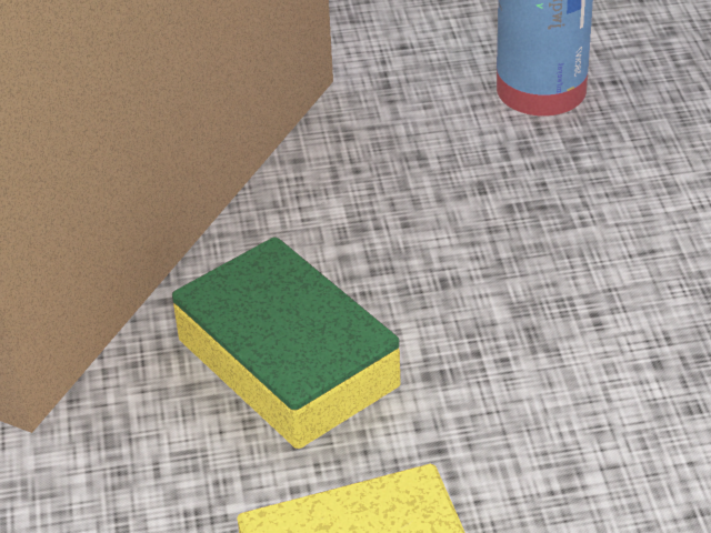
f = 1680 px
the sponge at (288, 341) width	2.7 inches
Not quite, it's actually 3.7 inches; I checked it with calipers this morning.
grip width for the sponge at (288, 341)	3.7 inches
